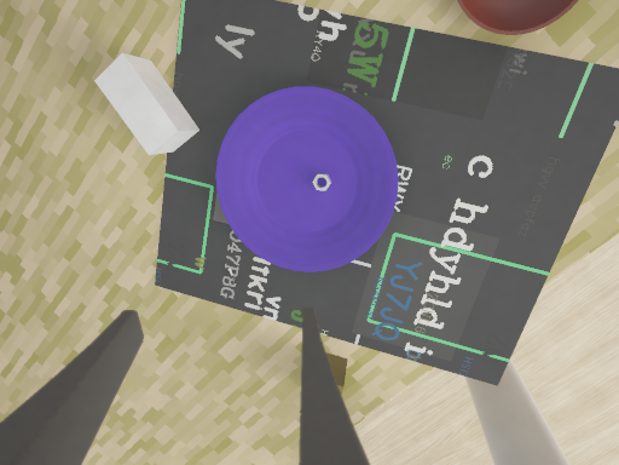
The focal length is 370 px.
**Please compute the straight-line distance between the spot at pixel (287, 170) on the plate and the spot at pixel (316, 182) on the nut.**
~1.4 in

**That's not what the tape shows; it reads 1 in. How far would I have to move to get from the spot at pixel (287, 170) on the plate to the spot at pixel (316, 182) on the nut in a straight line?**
That's given as 1 in.

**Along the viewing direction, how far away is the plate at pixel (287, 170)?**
The camera is 11.2 in from the plate at pixel (287, 170).

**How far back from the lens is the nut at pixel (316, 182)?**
Depth: 10.9 in.

